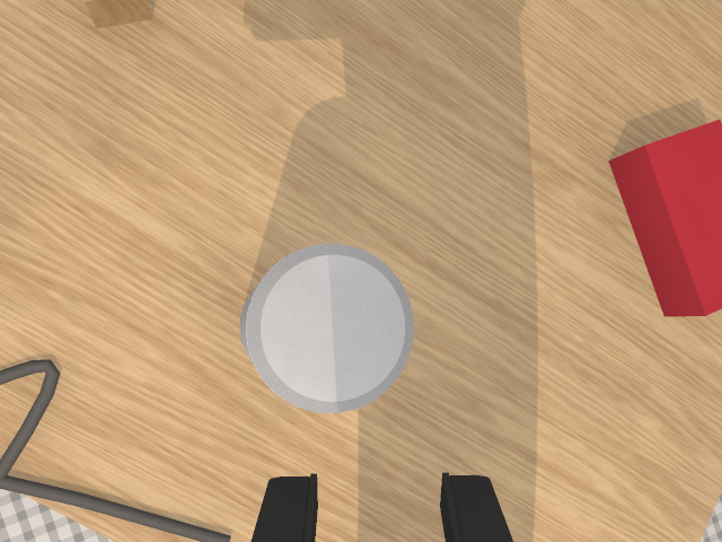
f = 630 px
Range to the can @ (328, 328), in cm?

19.3 centimetres

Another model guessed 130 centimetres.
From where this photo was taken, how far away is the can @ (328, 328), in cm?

19.3 centimetres

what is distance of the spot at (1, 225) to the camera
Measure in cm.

30.1 centimetres

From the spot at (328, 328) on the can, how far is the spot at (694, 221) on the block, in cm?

24.7 centimetres

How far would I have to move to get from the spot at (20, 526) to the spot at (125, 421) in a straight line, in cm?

6.3 centimetres

